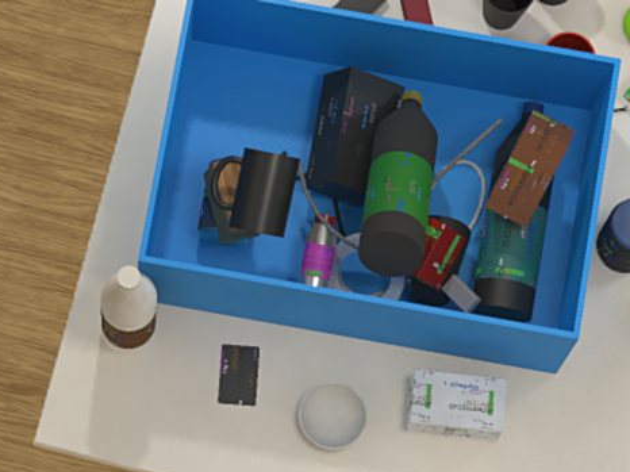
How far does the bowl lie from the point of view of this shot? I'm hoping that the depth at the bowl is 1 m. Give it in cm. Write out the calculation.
Physical span ≈ 9.4 cm
Edges: (299, 415), (367, 415)
Span in pixels = 367 - 299 = 68 px
Focal length ≈ 3030 px
Depth = focal length × physical span / span in pixels = 3030 × 9.4 / 68 = 418.9 cm
